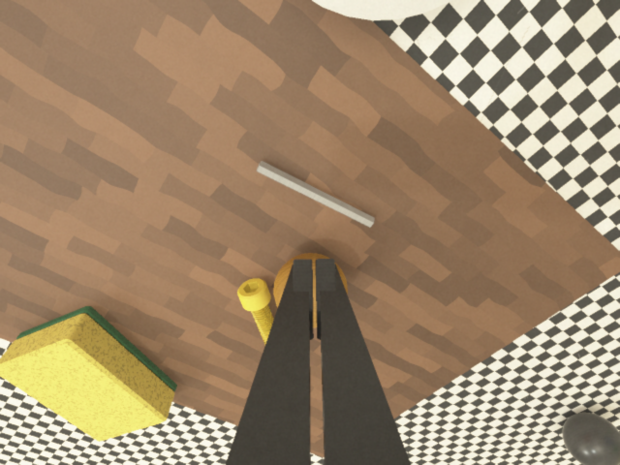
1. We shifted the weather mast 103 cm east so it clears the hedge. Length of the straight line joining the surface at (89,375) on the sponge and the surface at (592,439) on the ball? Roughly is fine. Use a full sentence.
A straight line from the surface at (89,375) on the sponge to the surface at (592,439) on the ball would be 38 cm long.
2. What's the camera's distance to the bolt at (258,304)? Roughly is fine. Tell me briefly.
The bolt at (258,304) is at a depth of 23 cm.
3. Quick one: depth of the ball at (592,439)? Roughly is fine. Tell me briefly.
The ball at (592,439) sits 31 cm from the camera.
